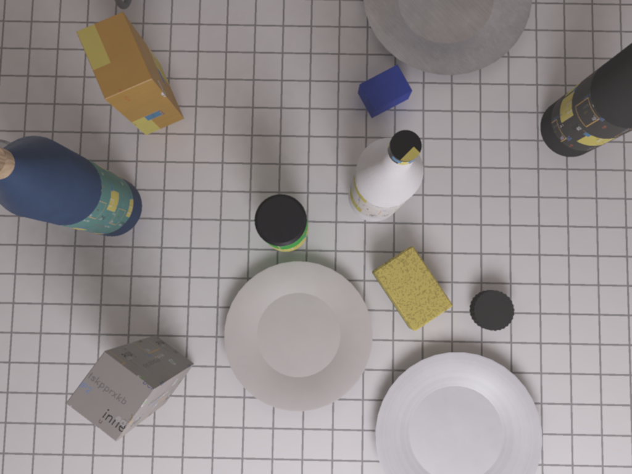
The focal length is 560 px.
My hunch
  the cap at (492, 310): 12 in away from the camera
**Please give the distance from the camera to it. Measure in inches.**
31

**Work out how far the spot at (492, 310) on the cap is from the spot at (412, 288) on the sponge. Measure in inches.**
4.7

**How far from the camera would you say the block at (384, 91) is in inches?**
31.6

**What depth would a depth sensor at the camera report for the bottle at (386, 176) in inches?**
23.5

